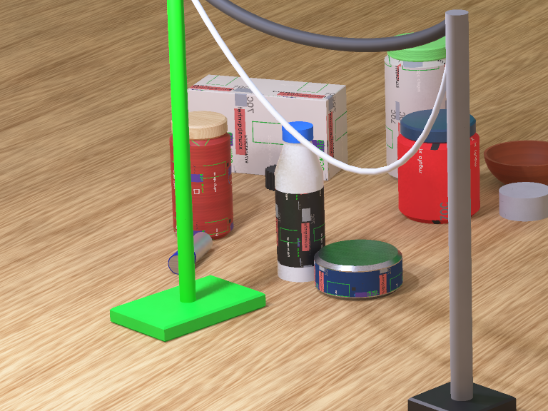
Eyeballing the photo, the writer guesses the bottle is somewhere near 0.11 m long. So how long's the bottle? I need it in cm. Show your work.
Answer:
Depth ~ 278.3 cm
Edge pixels: (297, 141), (302, 281)
Apparent size = sqrt((302 - 297)**2 + (281 - 141)**2) = 140 px
Focal length ~ 2890 px
Actual size = depth * apparent size / focal length = 278.3 * 140 / 2890 = 13.5 cm
